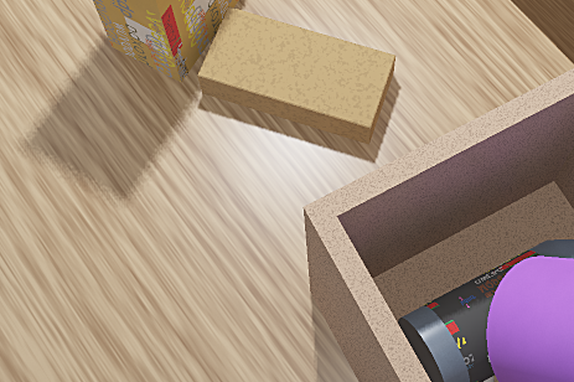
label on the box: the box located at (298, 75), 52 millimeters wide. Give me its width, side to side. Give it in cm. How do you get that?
Physical span = 5.2 cm, as given
There's nothing to calculate: the width is 5.2 cm.
